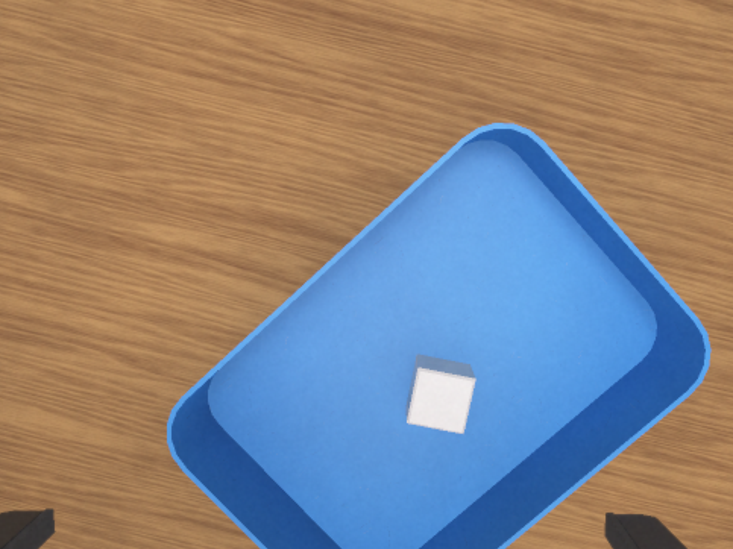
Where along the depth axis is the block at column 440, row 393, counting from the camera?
26.7cm

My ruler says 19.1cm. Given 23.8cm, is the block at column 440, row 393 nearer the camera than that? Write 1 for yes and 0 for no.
1

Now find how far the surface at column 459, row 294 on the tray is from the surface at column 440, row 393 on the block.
3.5cm

